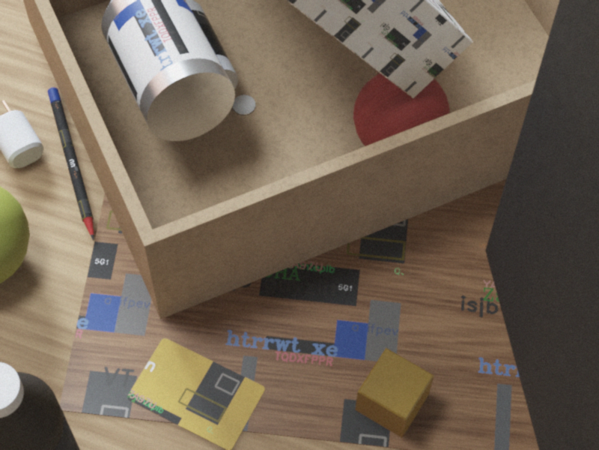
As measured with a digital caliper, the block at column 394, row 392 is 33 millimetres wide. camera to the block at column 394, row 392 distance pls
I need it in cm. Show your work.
Physical size ~ 3.3 cm (given)
Edge pixels: (367, 376), (420, 407)
Size in the image = sqrt((420 - 367)**2 + (407 - 376)**2) = 61 px
Focal length ~ 1290 px
Depth = focal length * physical size / size in the image = 1290 * 3.3 / 61 = 69.8 cm
